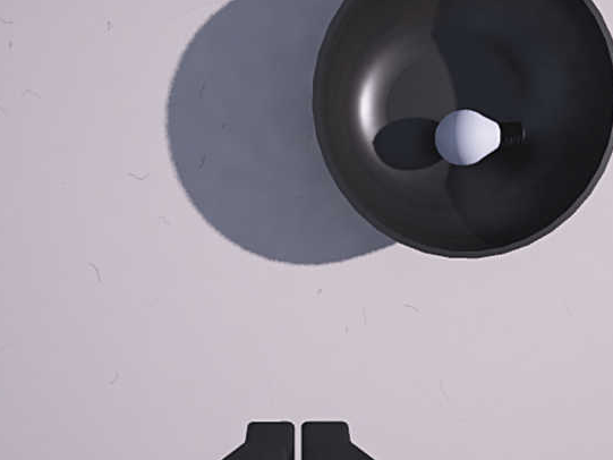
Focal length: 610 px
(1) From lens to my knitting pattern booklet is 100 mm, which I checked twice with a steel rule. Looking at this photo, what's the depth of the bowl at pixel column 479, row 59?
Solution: Approx. 294 mm.
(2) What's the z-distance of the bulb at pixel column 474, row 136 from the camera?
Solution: Approx. 270 mm.
